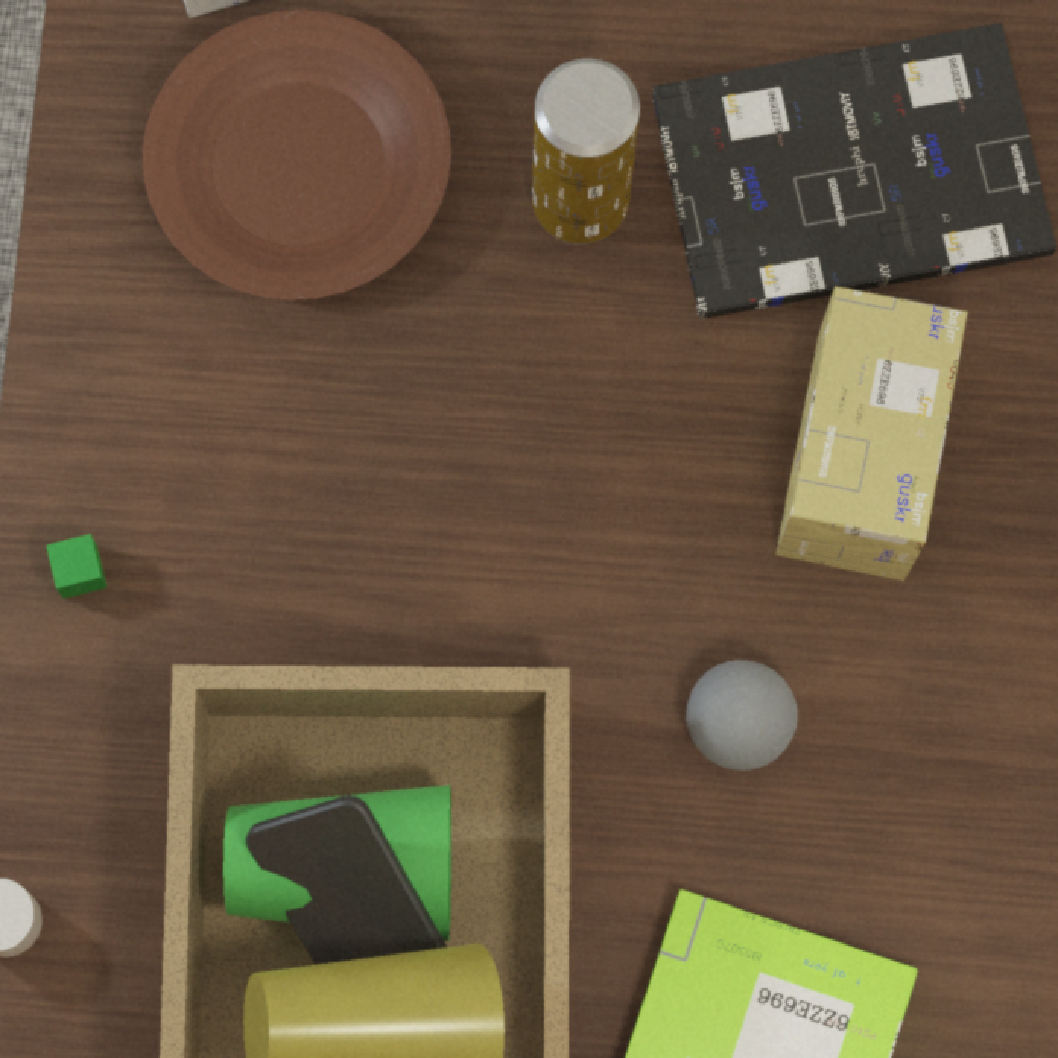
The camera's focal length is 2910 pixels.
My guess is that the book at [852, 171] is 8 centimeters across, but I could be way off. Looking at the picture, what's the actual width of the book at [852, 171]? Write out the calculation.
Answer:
Distance from the camera: about 158.4 cm
Opposite edges: (832, 53), (875, 286)
Size in pixels = sqrt((875 - 832)^2 + (286 - 53)^2) = 237 px
True size = distance from the camera * size in pixels / focal length = 158.4 * 237 / 2910 = 12.9 cm
